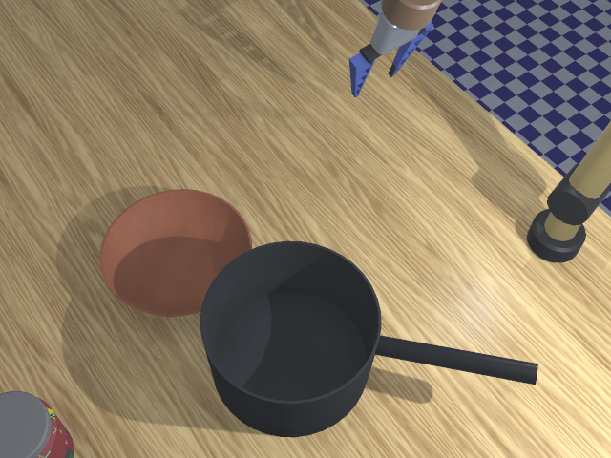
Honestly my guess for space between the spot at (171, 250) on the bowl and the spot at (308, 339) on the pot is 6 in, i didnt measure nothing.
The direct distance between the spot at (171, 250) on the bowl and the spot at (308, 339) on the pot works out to 9 in.
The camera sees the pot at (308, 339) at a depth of 36 in.
